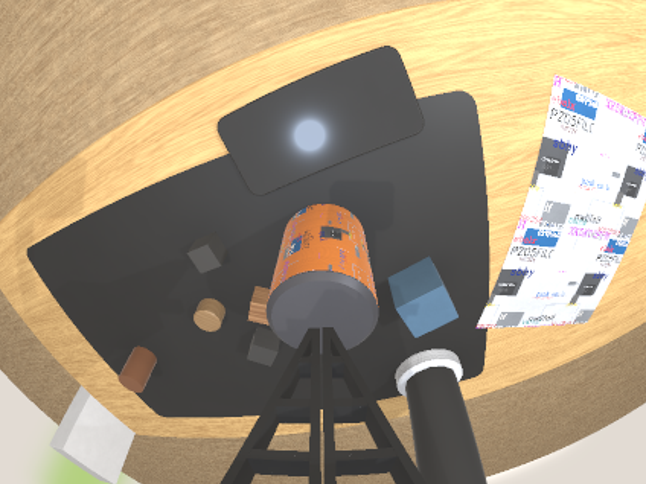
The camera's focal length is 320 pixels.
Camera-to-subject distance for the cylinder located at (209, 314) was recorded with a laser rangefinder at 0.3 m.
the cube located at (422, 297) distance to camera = 0.26 m
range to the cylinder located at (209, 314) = 0.3 m
